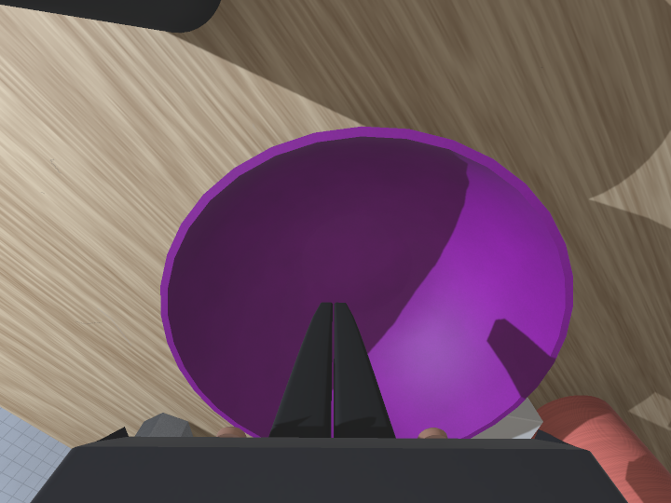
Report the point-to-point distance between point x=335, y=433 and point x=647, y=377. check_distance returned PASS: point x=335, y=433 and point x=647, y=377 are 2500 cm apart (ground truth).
About 29.8 cm, going by the photo. Is 2500 cm a typo?
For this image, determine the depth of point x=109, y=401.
26.1 cm.
